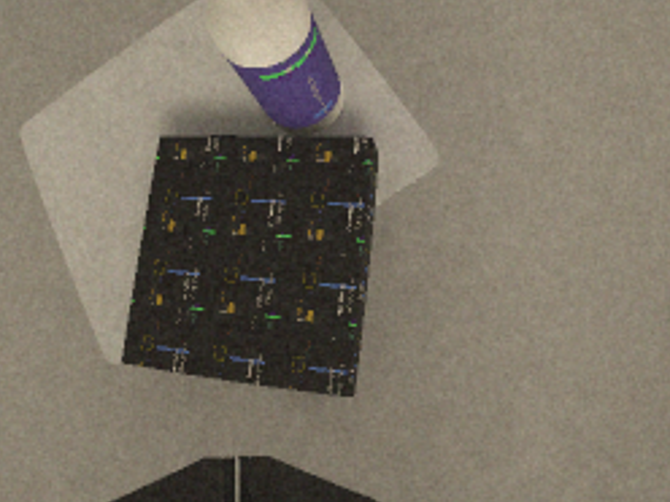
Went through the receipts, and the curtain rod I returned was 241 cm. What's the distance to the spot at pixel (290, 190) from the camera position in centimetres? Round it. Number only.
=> 41
